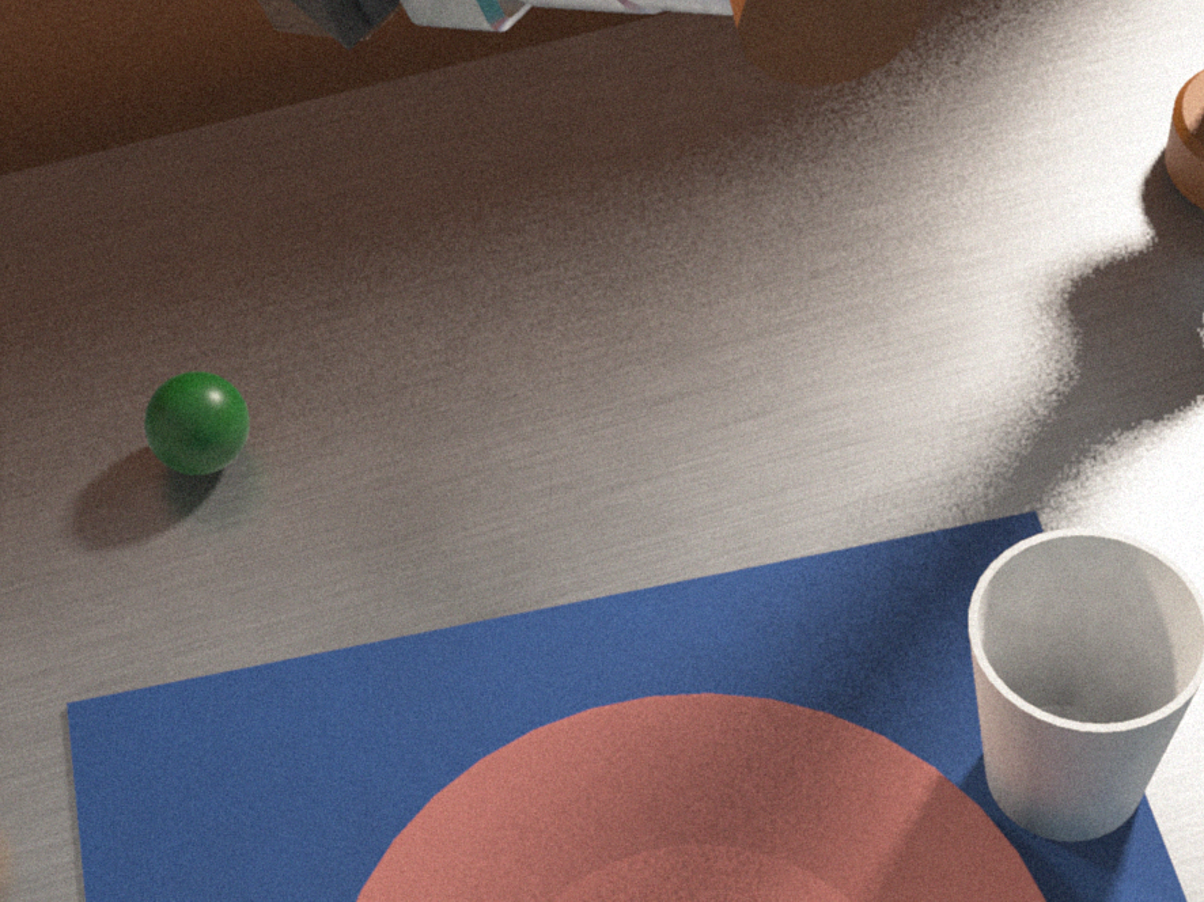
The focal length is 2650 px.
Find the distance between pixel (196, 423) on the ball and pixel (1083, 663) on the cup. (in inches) ~14.4 in.
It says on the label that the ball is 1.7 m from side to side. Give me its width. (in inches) I think there's been a mix-up: it looks like 1.7 in, not 1.7 m.
